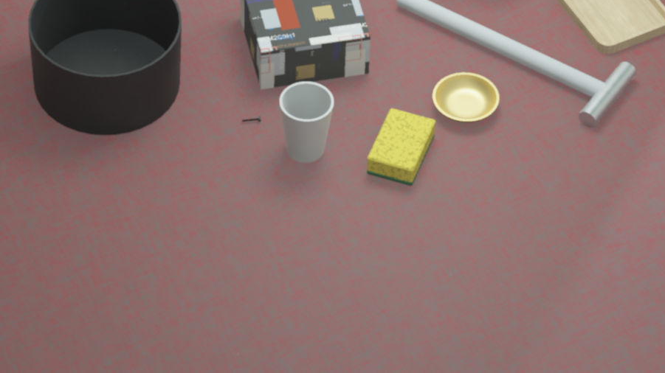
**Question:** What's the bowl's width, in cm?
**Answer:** Maybe 9 cm.

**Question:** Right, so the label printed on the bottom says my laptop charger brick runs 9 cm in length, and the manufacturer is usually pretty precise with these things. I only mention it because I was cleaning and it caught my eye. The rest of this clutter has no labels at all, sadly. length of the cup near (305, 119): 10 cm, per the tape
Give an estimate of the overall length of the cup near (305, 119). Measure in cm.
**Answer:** The stated value is 10 cm.

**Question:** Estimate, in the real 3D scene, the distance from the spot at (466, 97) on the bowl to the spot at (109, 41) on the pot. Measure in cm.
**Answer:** Straight line: 46 cm.

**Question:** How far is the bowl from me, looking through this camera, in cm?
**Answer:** The camera is 436 cm from the bowl.

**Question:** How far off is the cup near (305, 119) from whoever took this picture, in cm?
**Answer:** It's 421 cm away.

